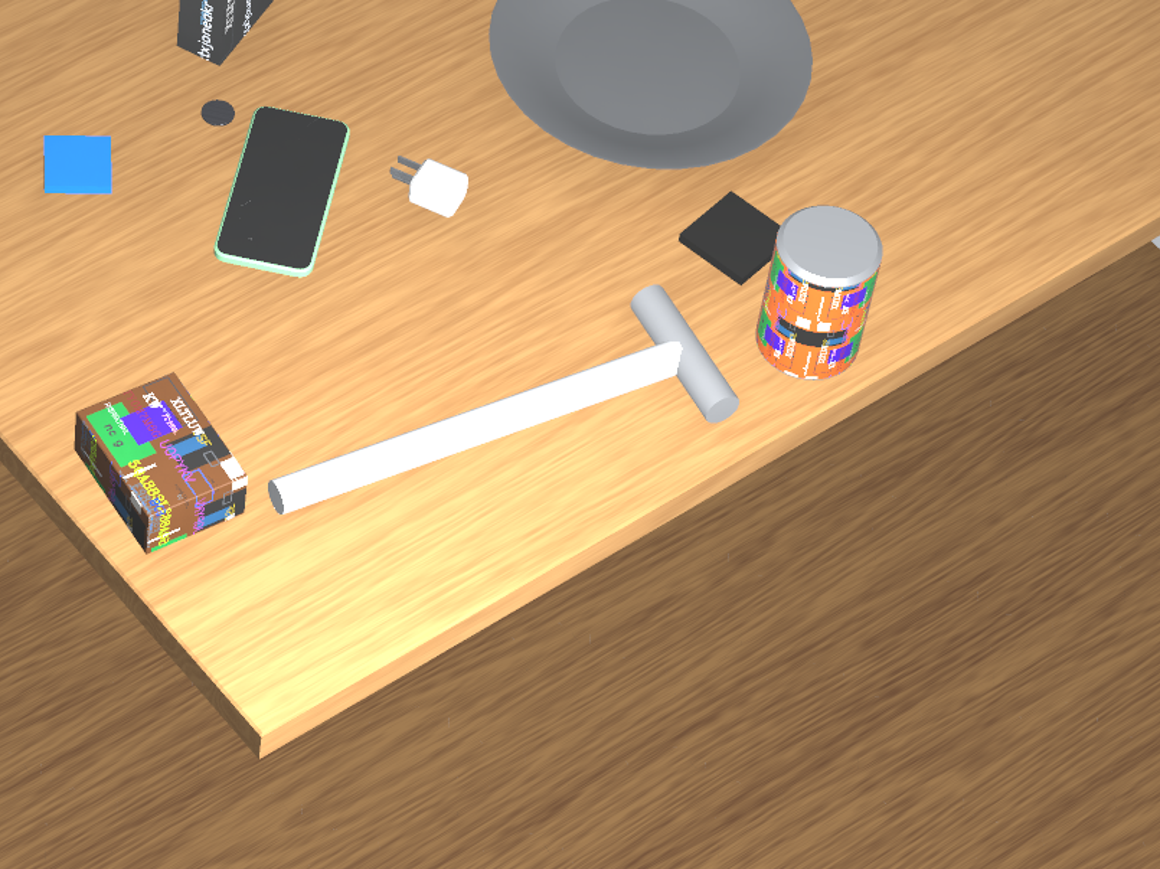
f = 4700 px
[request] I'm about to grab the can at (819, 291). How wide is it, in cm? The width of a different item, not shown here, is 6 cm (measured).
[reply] 7 cm
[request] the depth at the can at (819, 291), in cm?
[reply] 323 cm
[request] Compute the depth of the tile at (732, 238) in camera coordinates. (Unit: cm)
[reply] 337 cm
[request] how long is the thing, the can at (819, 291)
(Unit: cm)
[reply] 12 cm
